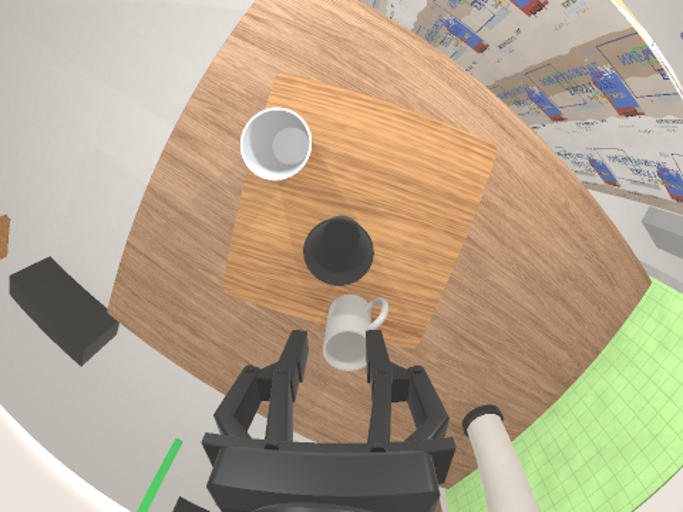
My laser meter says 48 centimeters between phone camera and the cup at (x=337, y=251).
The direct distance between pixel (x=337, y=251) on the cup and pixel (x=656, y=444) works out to 66 centimeters.
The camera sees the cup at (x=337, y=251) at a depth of 48 centimeters.
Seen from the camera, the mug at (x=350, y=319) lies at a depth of 43 centimeters.
